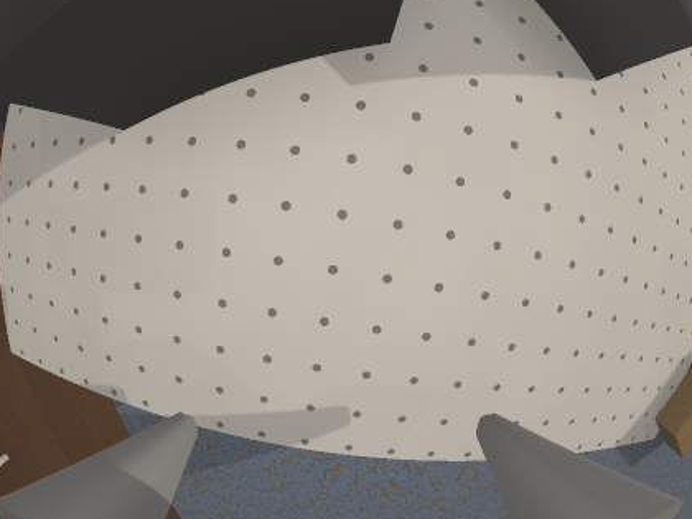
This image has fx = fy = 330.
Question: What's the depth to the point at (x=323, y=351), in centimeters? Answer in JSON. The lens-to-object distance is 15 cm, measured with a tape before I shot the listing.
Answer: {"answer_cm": 15}

